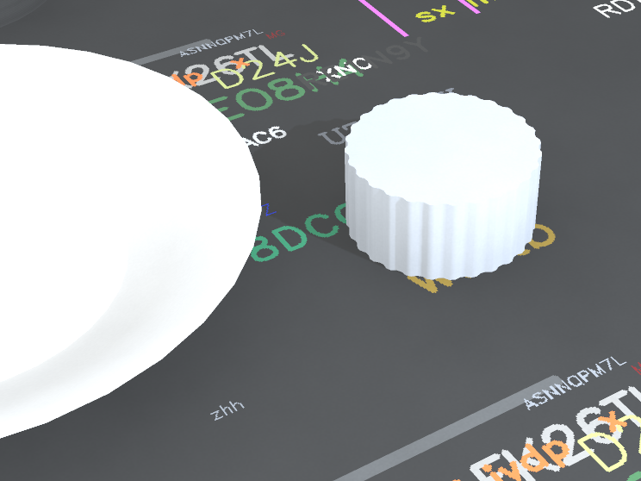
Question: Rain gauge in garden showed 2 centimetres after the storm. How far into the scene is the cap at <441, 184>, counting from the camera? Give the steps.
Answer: True span ~ 5.6 cm
Opposite edges: (345, 186), (538, 186)
Apparent span = 538 - 345 = 193 px
Focal length ~ 1300 px
Depth = focal length * true span / apparent span = 1300 * 5.6 / 193 = 37.7 cm
